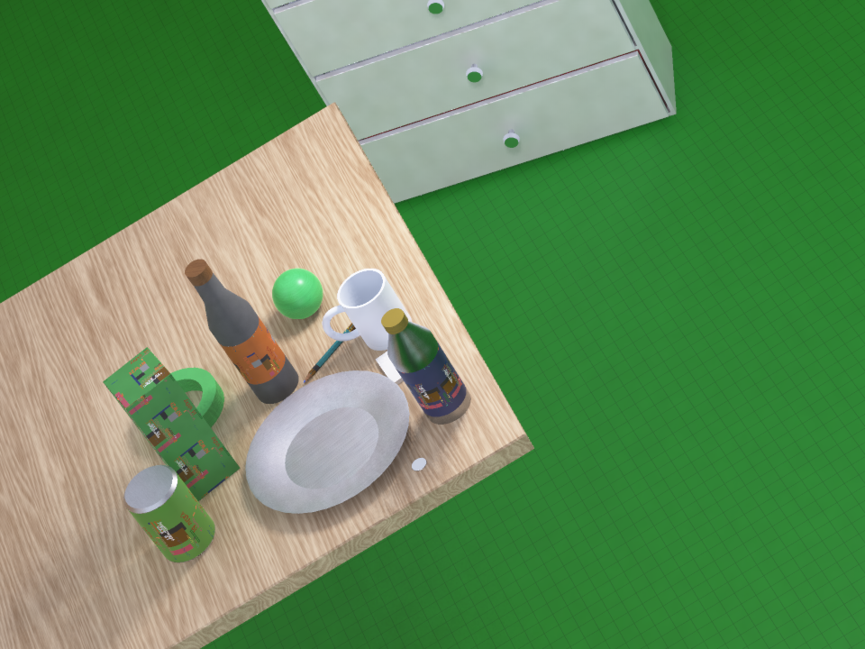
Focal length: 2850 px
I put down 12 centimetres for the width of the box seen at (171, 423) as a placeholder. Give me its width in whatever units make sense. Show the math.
Distance ~ 351.0 cm
Edge pixels: (148, 442), (195, 406)
Size in pixels = sqrt((195 - 148)**2 + (442 - 406)**2) = 59 px
Actual size = distance * size in pixels / focal length = 351.0 * 59 / 2850 = 7.3 cm
